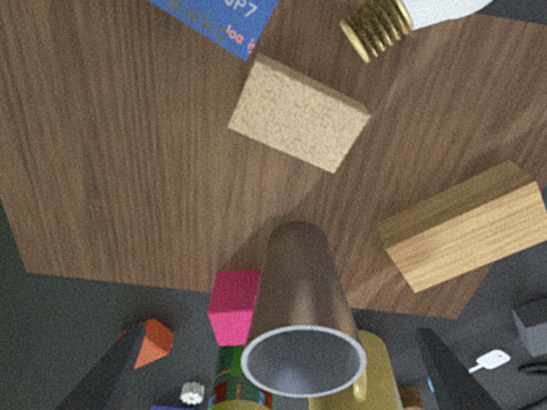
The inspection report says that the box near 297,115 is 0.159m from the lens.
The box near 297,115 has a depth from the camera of 0.159m.
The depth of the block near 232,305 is 0.223m.
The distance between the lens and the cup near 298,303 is 0.158m.
